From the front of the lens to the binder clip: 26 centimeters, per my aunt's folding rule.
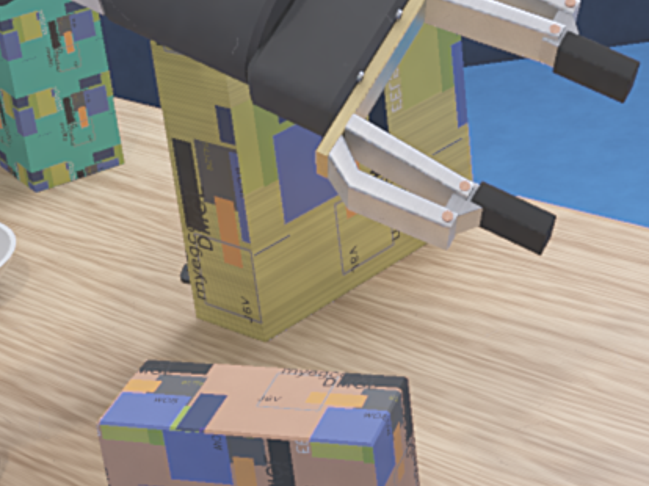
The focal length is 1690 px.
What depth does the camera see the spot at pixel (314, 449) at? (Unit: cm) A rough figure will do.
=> 49 centimeters
